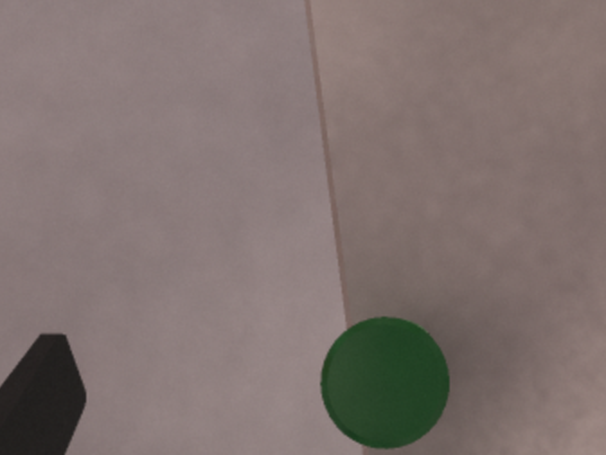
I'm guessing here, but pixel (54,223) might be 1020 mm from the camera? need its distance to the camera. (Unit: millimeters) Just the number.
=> 1176
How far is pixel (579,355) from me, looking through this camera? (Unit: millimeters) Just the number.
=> 206
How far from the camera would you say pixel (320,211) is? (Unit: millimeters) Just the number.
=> 1113
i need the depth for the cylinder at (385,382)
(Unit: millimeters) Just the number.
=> 127
